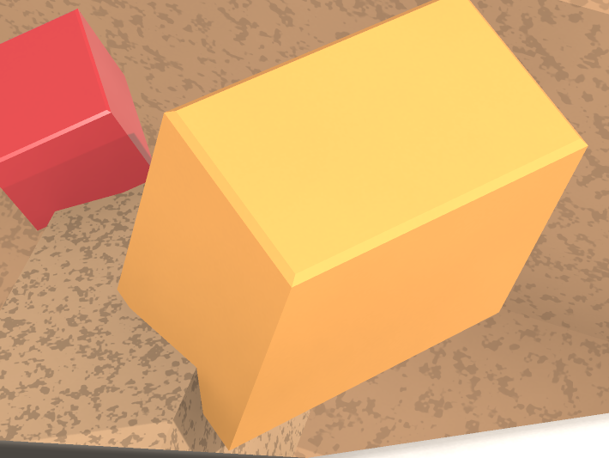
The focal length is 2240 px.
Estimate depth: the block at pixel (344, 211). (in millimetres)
385
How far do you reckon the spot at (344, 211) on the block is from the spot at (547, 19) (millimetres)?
93
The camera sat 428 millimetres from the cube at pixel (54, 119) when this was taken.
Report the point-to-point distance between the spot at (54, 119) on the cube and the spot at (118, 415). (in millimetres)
63
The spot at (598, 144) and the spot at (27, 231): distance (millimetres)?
149
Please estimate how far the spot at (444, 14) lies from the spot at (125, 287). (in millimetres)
79
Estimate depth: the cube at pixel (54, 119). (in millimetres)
428
